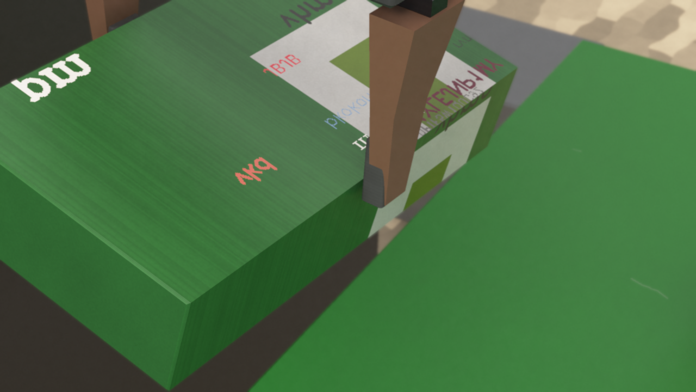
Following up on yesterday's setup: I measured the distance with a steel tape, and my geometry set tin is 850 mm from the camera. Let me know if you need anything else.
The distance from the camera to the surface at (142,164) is 458 mm.
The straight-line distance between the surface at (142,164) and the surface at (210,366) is 655 mm.
